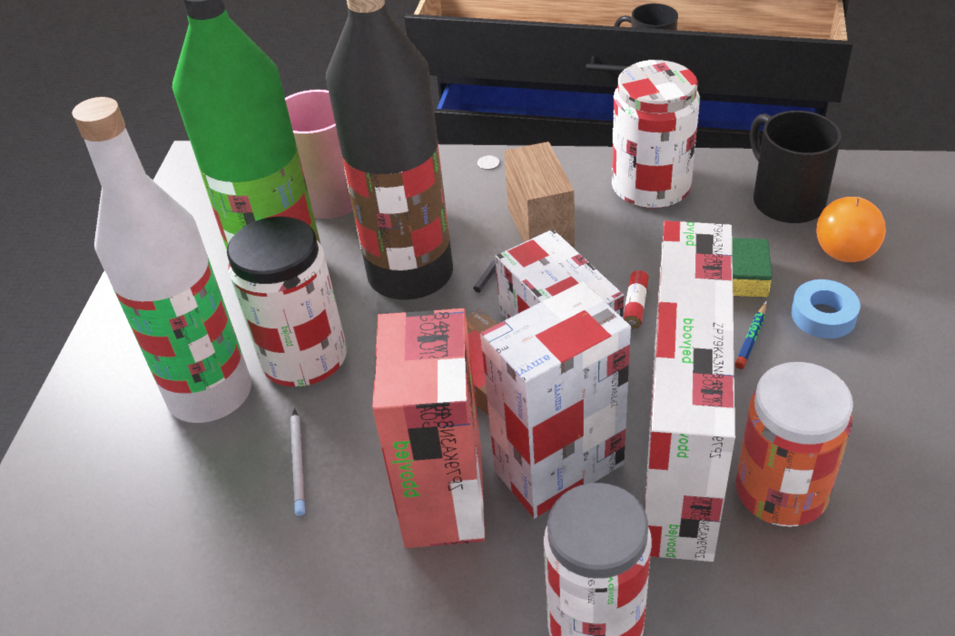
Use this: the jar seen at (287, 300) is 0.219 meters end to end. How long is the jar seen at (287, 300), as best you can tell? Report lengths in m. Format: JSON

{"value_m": 0.219}

